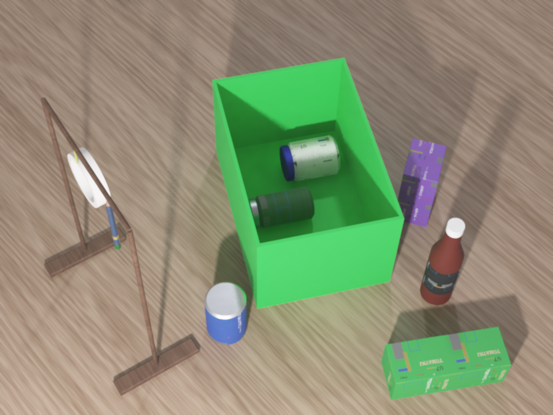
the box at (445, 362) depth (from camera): 1.7 m.
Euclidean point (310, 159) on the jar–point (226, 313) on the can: 0.39 m.
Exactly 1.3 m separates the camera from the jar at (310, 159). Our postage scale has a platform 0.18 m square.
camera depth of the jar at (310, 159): 1.3 m.
